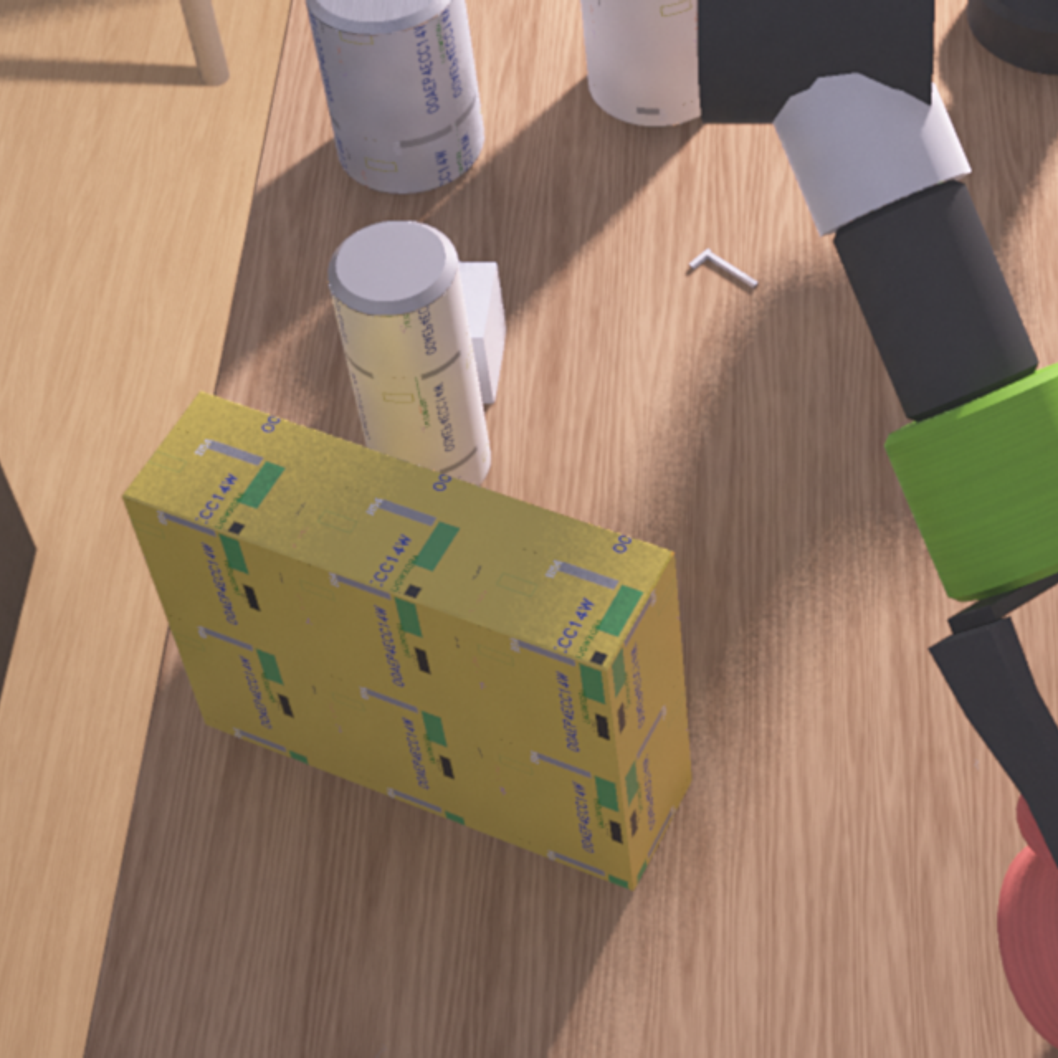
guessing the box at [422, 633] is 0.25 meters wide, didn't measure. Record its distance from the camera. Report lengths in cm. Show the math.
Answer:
True size ≈ 22.8 cm
Opposite edges: (129, 517), (688, 735)
Apparent size = √((688 - 129)² + (735 - 517)²) = 600 px
Focal length ≈ 2390 px
Depth = focal length · true size / apparent size = 2390 · 22.8 / 600 = 90.8 cm
